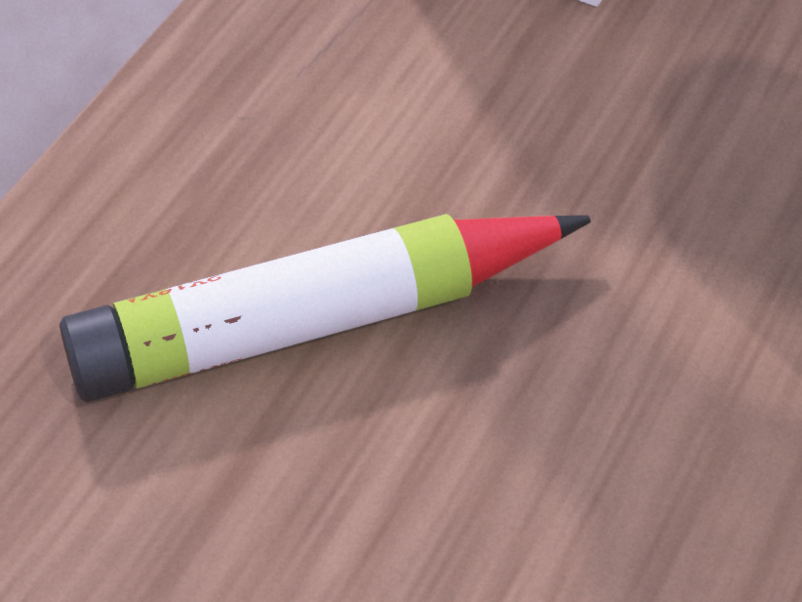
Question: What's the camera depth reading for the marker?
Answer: 31.7 centimetres

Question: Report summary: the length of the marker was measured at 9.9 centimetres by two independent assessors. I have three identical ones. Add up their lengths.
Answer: 29.7 centimetres

